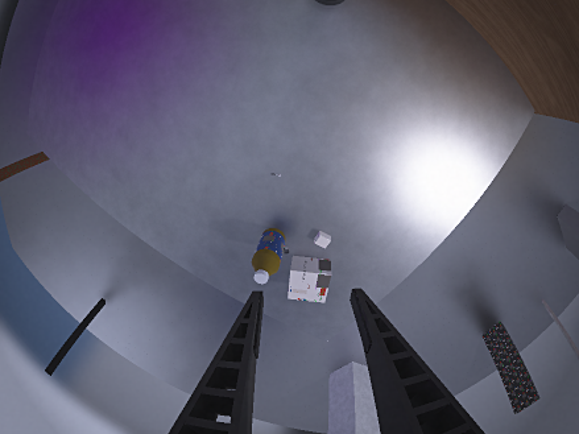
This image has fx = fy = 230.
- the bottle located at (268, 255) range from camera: 516 mm
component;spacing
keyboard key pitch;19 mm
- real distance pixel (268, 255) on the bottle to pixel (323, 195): 195 mm
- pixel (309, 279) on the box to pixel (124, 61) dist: 810 mm
